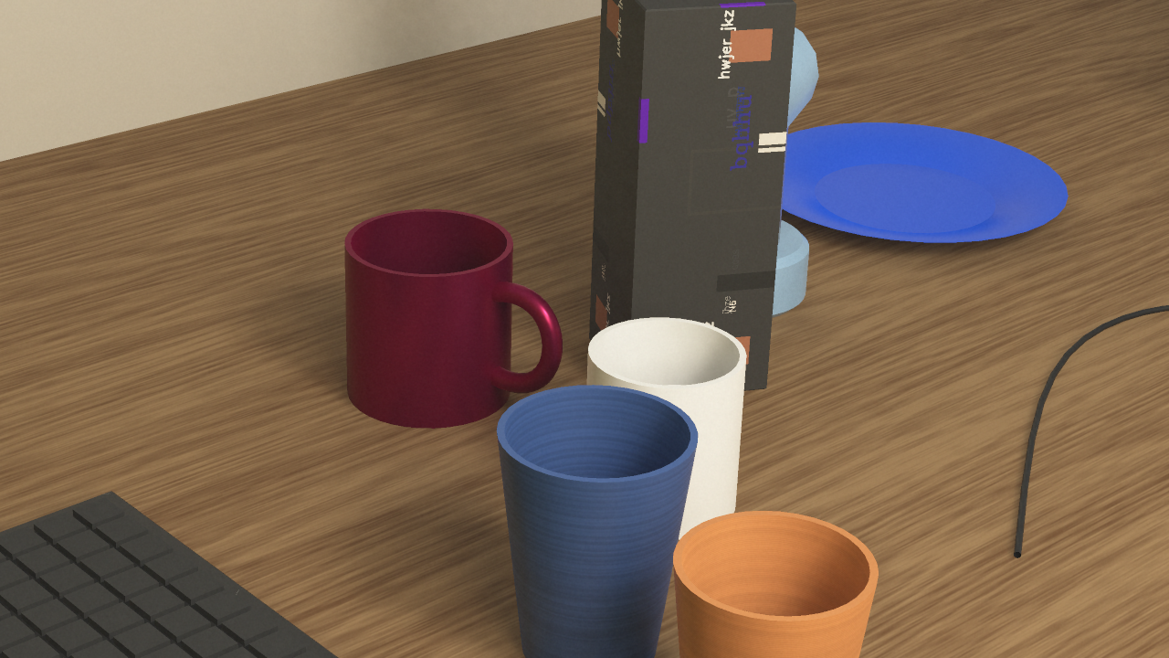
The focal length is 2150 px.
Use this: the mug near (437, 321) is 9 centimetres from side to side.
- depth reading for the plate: 116 centimetres
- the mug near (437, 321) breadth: 9 centimetres
